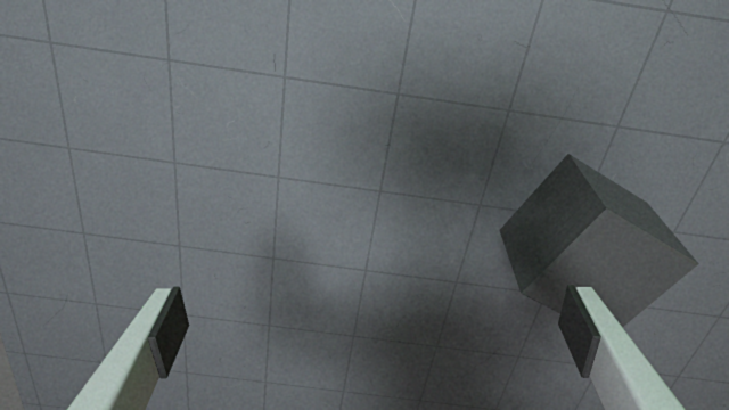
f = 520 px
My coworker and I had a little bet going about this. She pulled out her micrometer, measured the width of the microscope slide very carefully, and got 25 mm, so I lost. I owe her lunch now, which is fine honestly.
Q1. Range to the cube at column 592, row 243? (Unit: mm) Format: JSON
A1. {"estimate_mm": 215}

